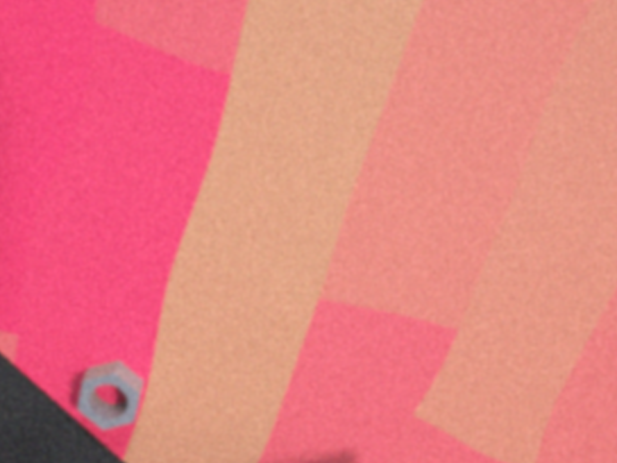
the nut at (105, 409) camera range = 12 centimeters
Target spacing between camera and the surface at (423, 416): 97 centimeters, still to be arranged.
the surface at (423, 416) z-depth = 13 centimeters
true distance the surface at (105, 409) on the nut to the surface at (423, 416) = 5 centimeters
